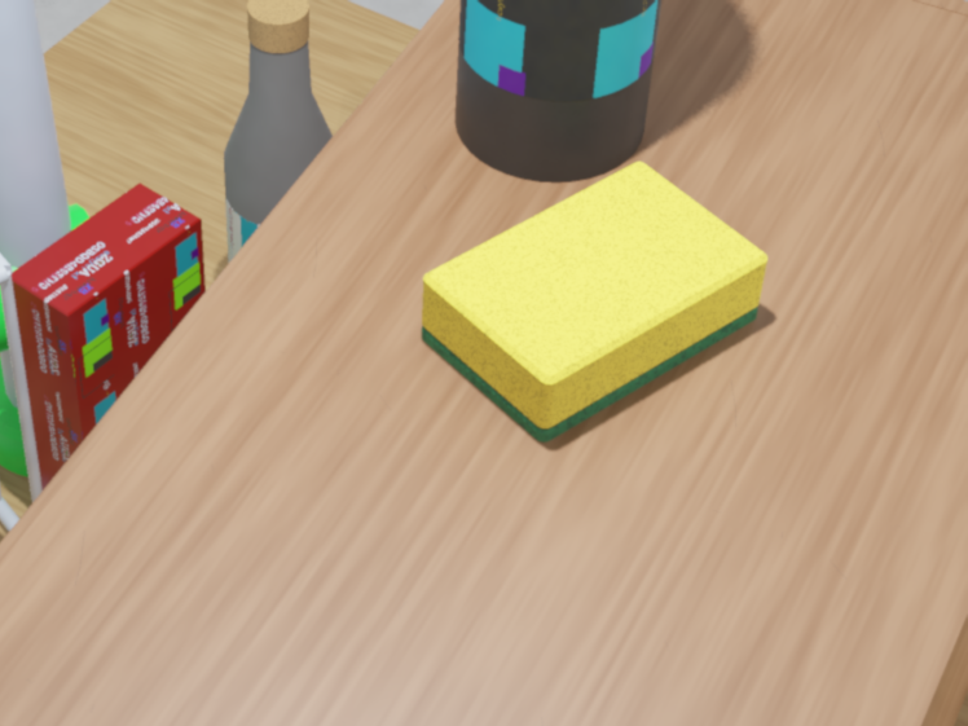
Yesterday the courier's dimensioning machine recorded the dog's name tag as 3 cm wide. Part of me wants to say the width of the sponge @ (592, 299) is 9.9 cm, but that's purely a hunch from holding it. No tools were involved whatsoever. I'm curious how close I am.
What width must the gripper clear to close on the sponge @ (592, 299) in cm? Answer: 7.4 cm
